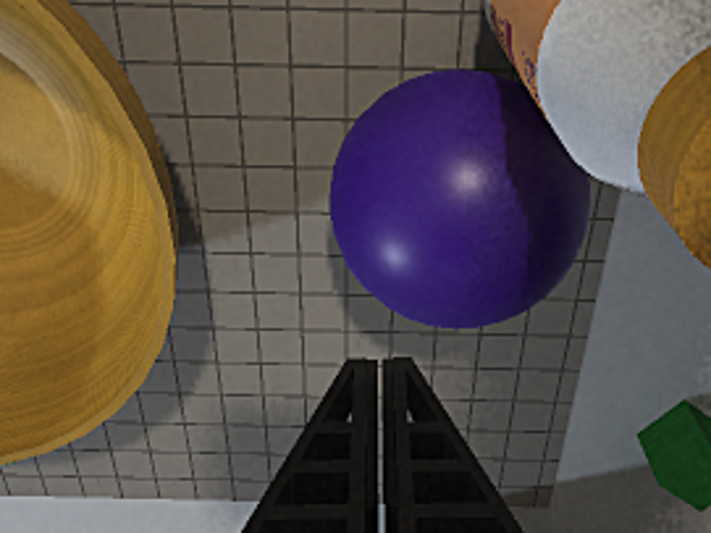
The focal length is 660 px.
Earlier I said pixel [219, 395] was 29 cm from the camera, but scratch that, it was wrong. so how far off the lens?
27 cm or so.
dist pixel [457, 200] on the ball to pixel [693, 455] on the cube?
~16.9 cm
